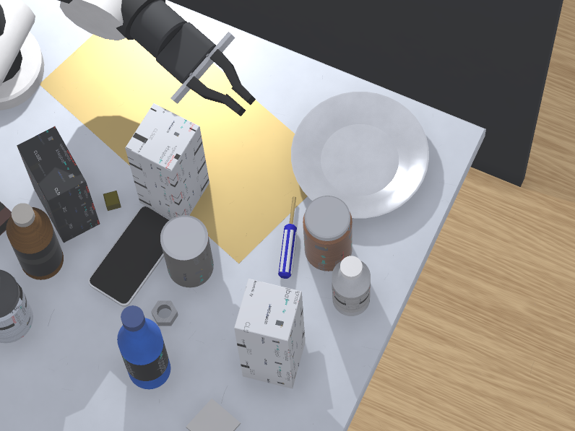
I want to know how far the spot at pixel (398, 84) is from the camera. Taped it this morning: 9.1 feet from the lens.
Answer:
9.1 feet.
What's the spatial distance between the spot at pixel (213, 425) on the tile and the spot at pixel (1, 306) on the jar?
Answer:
0.9 feet.
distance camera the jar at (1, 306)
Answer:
6.8 feet.
